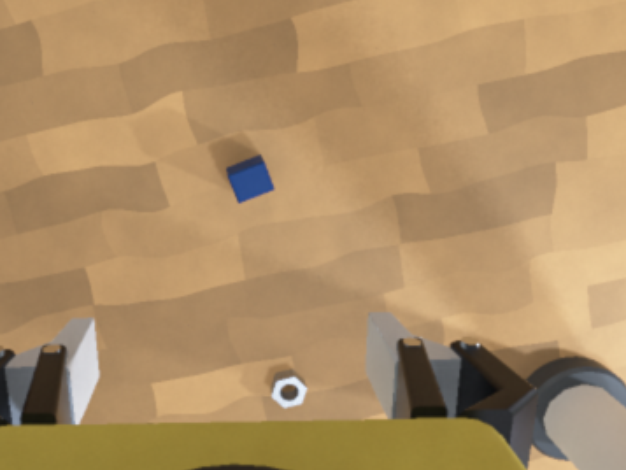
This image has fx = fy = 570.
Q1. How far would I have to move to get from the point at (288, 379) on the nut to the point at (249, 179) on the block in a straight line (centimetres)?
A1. 17.5

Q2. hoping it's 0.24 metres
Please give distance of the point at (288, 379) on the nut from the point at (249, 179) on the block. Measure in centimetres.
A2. 17.5

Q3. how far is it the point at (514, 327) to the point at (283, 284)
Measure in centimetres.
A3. 19.7

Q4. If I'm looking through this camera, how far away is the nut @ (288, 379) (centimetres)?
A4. 47.5

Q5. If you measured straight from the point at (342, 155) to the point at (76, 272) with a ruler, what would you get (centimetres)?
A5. 22.9

